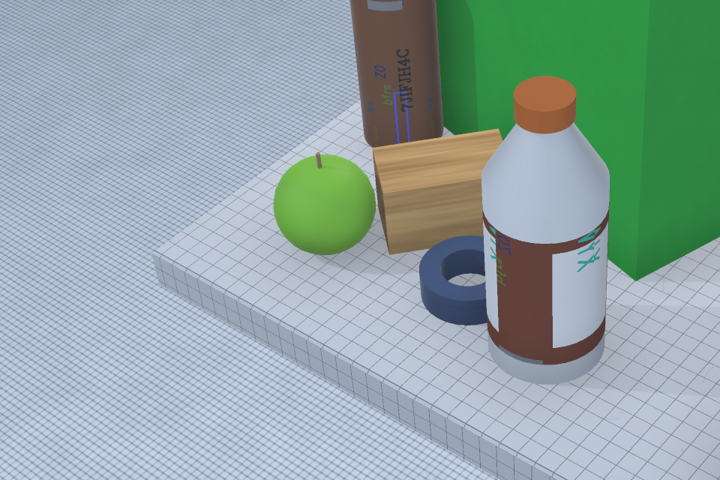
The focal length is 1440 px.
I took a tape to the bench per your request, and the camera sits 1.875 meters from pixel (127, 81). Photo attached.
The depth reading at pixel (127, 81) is 1.875 meters.
